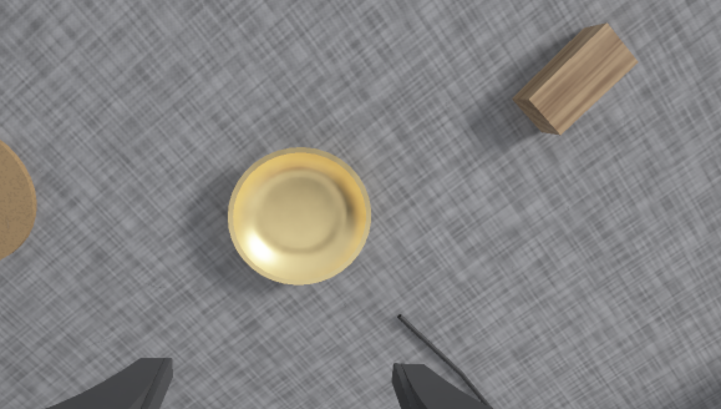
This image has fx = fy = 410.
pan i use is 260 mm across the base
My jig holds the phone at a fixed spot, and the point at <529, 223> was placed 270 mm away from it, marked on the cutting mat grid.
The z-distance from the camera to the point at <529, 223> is 270 mm.
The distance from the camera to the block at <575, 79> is 233 mm.
